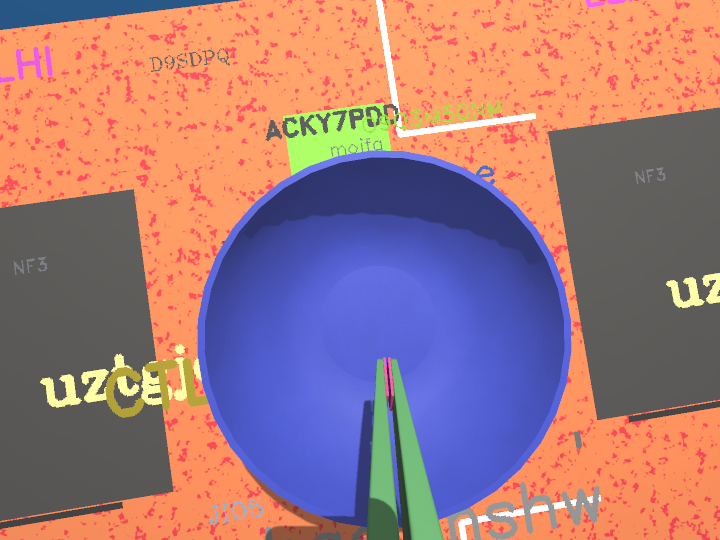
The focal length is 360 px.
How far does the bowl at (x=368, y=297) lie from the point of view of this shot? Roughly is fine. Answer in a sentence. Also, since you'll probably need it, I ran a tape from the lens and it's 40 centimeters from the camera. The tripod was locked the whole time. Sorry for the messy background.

That's 40 centimeters.

